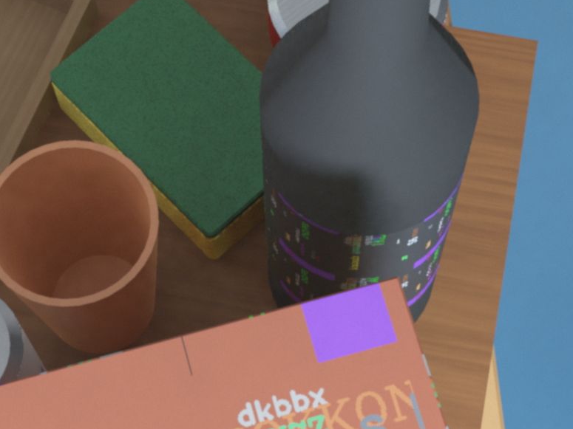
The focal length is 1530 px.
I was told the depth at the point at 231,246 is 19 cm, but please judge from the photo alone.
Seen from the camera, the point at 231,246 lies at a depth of 70 cm.
